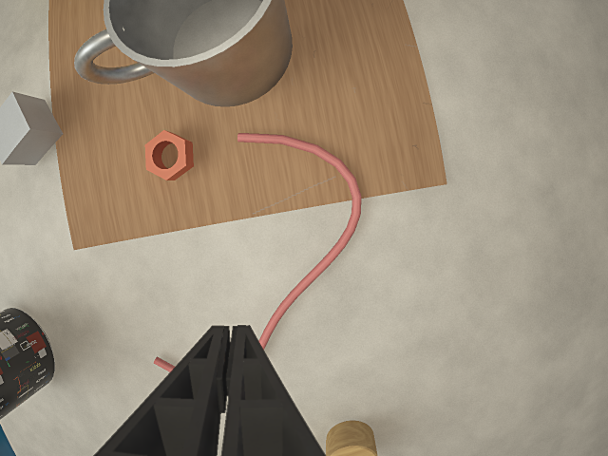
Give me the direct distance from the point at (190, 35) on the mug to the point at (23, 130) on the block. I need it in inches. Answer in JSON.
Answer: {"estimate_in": 4.9}
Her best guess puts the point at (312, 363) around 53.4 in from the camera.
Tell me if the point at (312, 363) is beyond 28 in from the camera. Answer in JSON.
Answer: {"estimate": false}
